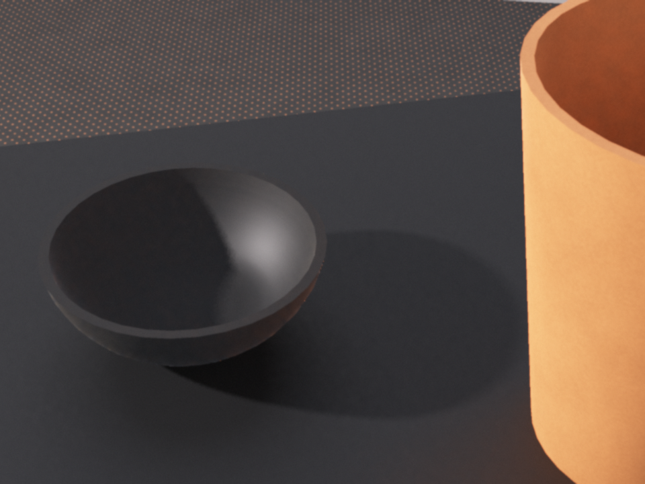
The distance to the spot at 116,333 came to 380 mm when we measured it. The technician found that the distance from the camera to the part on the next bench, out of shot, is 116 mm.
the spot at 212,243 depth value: 459 mm
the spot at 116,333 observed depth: 380 mm
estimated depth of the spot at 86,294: 428 mm
